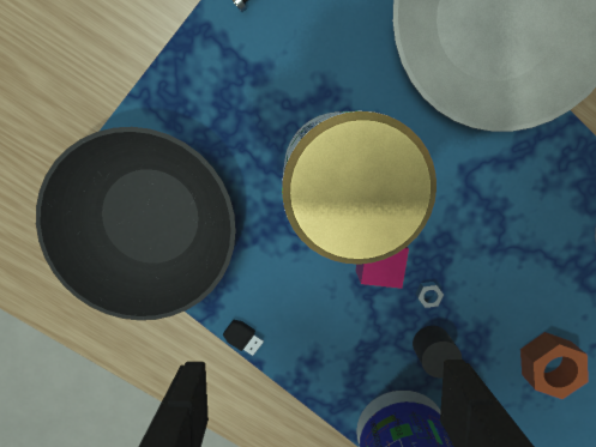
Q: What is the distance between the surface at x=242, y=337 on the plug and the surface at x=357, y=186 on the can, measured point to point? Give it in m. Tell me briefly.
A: 0.176 m or so.
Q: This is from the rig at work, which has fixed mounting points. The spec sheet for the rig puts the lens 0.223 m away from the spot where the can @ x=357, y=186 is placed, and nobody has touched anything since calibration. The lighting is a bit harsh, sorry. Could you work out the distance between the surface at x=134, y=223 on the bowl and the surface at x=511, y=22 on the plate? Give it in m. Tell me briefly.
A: I get 0.285 m.
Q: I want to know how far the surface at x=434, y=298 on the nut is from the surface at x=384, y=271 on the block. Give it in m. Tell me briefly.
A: 0.056 m
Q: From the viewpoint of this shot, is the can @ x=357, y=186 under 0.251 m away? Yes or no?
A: yes
